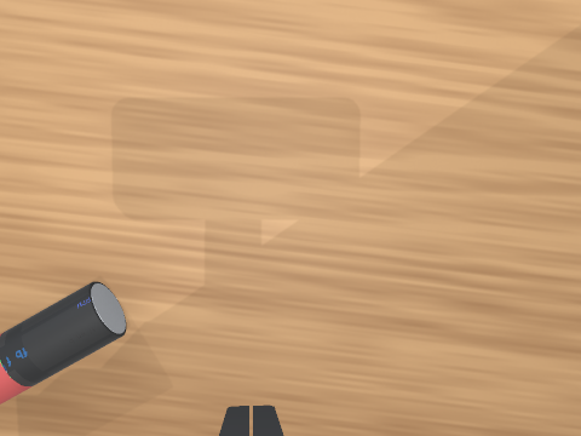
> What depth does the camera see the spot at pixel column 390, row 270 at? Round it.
I'd estimate 15 cm.
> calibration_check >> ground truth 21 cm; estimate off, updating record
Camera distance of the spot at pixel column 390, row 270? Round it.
The answer is 21 cm.
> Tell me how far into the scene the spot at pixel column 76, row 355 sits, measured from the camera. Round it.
It's 18 cm away.
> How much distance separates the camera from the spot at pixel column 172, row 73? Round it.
20 cm.
